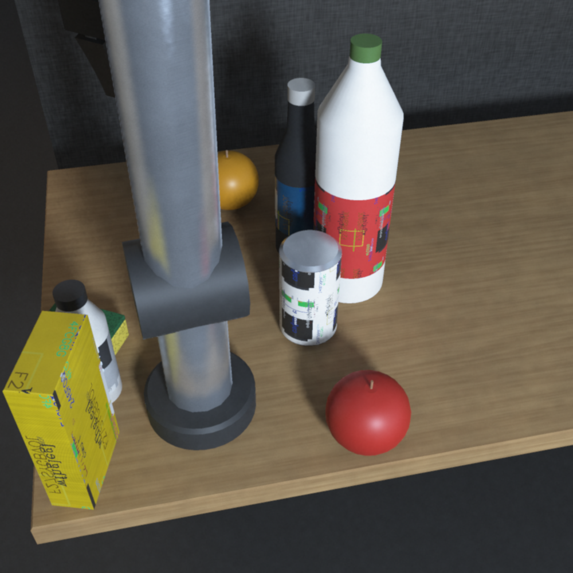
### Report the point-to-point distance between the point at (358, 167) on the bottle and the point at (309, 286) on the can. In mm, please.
Straight-line distance, the point at (358, 167) on the bottle to the point at (309, 286) on the can: 132 mm.

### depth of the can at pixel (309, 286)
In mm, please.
The can at pixel (309, 286) is at a depth of 764 mm.

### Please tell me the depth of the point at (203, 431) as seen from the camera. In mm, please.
Measured from the camera, the point at (203, 431) is 712 mm away.

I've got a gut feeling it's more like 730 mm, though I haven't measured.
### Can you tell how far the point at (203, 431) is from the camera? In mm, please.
The z-distance from the camera to the point at (203, 431) is 712 mm.

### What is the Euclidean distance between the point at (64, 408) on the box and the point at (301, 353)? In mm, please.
The Euclidean distance from the point at (64, 408) on the box to the point at (301, 353) measures 306 mm.

